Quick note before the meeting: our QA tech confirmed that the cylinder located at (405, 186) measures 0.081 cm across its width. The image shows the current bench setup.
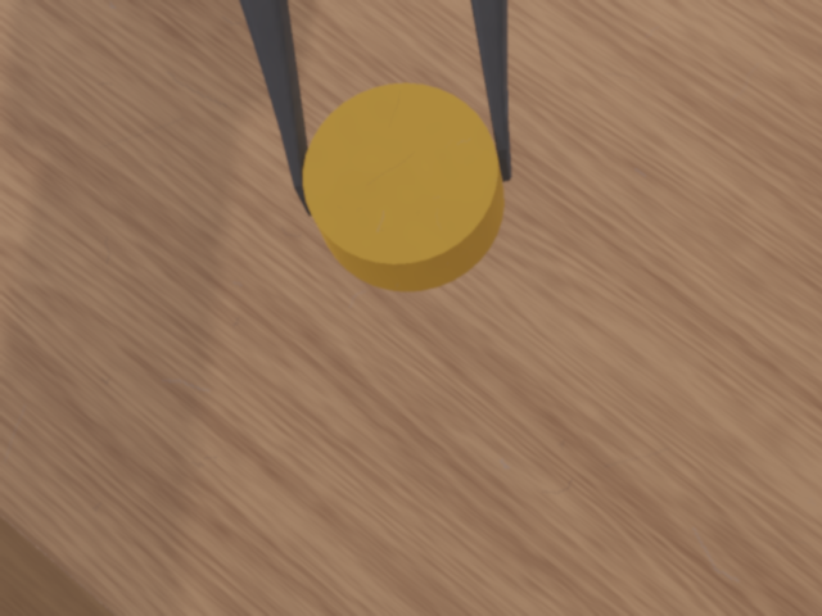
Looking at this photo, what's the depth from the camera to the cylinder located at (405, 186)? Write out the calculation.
0.081 cm can't be right, so I'll go by the picture.
Physical size: about 4.5 cm
Opposite edges: (317, 225), (494, 149)
Size in pixels = sqrt((494 - 317)^2 + (225 - 149)^2) = 193 px
Focal length: about 1710 px
Distance from the camera = focal length * physical size / size in pixels = 1710 * 4.5 / 193 = 39.9 cm
